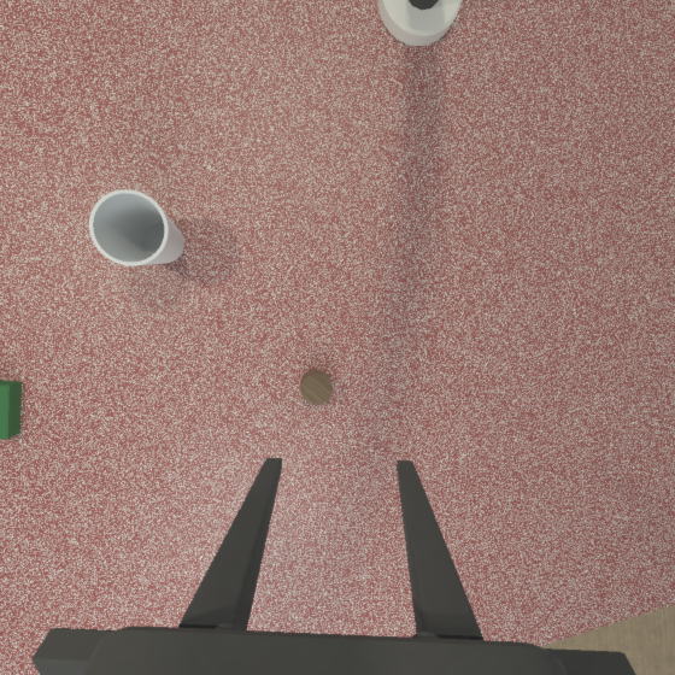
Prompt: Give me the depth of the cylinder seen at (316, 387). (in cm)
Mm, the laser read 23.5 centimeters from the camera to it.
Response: 23.5 centimeters, as you mentioned.

